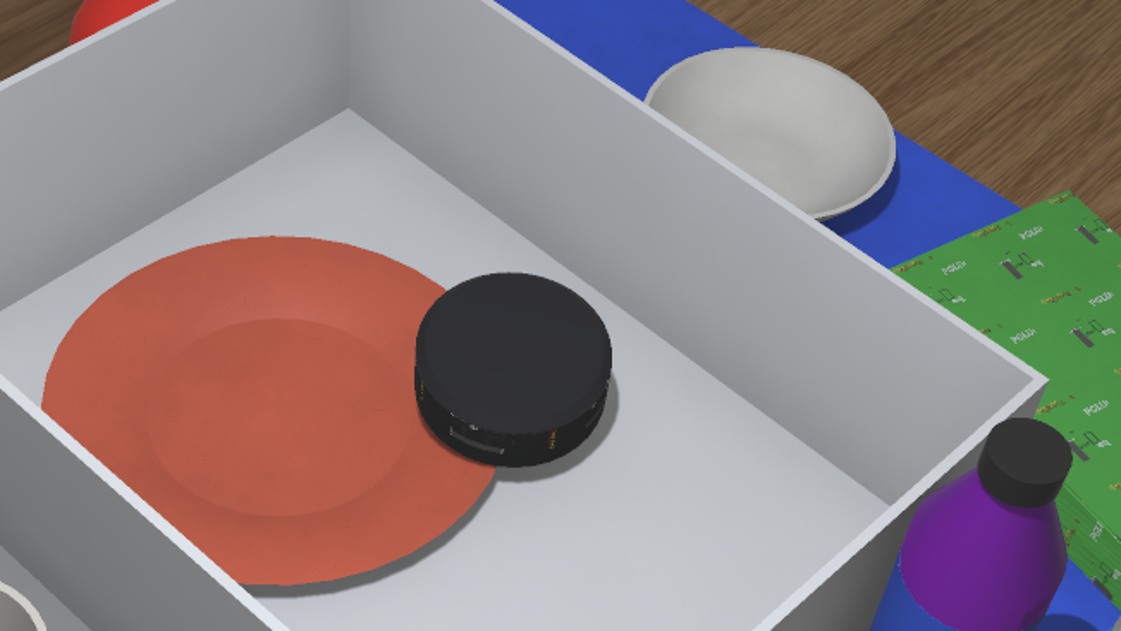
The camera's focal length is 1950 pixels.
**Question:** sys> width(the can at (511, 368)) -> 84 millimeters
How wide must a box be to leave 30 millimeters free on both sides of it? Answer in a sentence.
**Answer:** That would be 144 millimeters.

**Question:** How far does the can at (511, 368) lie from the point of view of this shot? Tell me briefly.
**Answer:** 835 millimeters from the camera.

